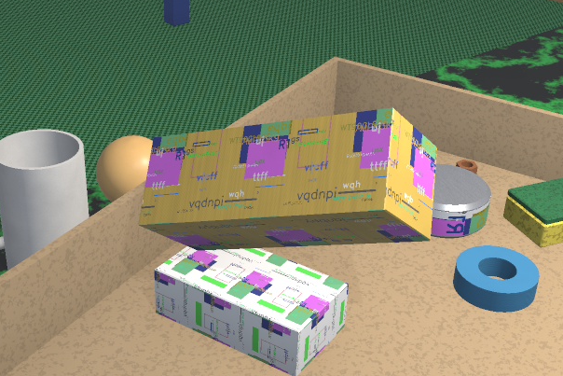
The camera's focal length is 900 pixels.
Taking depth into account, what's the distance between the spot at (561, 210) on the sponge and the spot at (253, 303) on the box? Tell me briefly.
Somewhere around 0.318 m.
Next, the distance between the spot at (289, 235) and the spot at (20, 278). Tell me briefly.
About 0.184 m.
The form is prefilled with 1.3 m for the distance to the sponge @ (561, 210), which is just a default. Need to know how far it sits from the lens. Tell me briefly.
0.793 m, roughly.
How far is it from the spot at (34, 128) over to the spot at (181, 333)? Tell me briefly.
1.784 m
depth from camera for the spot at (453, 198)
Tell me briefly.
The camera is 0.796 m from the spot at (453, 198).
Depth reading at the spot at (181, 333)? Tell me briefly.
Maybe 0.673 m.
